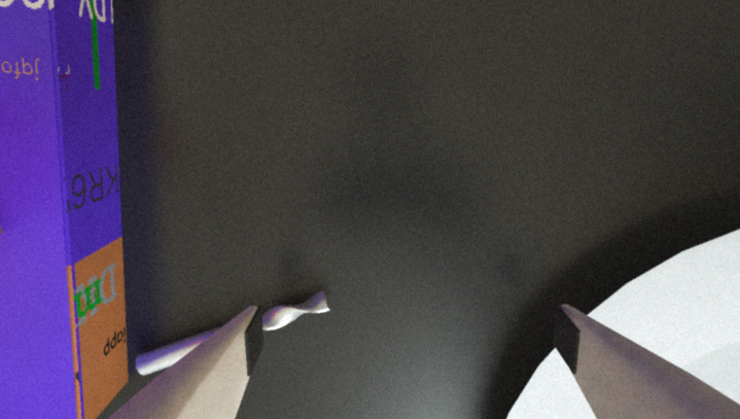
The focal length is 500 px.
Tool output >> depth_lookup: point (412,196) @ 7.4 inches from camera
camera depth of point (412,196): 7.4 inches
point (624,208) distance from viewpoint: 7.4 inches
